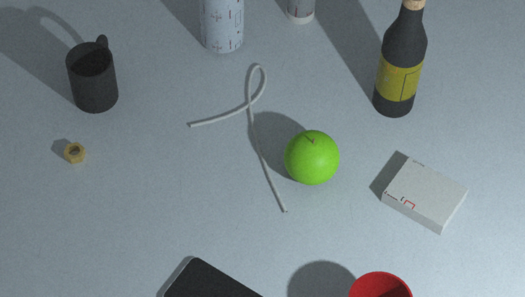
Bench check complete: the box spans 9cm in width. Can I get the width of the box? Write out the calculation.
True span = 9.0 cm (your figure)
Answer: 9.0 cm
